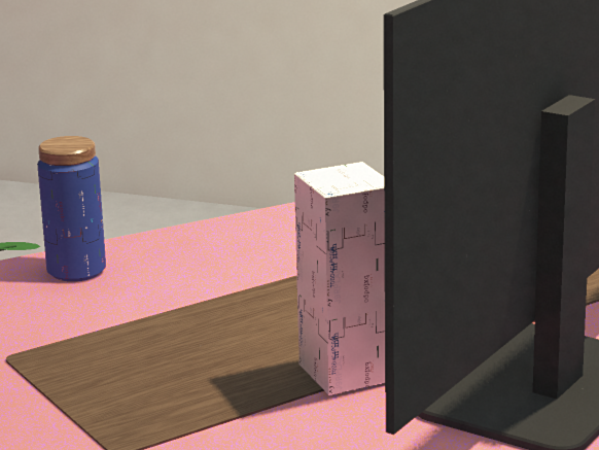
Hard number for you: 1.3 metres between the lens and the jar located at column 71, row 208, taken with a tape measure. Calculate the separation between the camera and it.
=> That's 1.3 metres.
